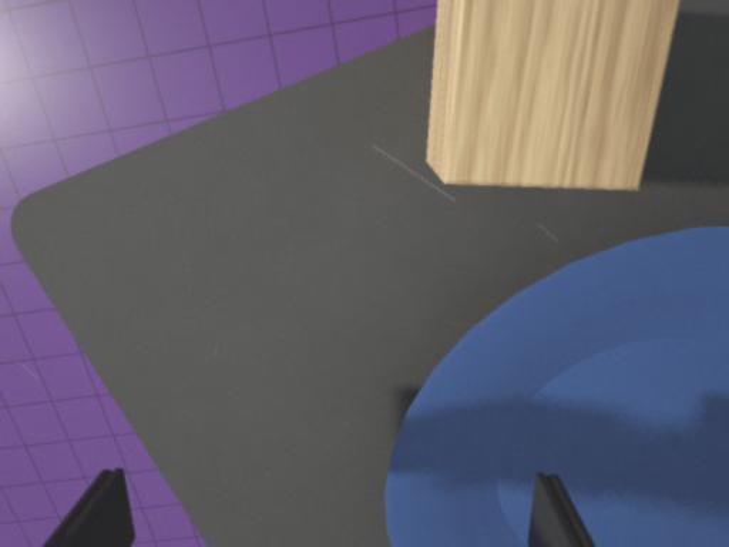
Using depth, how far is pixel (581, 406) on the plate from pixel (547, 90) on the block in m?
They're about 0.11 m apart.

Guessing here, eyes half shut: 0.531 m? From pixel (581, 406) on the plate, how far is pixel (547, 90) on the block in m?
Around 0.11 m, point to point.

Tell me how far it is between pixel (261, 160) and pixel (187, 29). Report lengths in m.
Around 0.038 m.

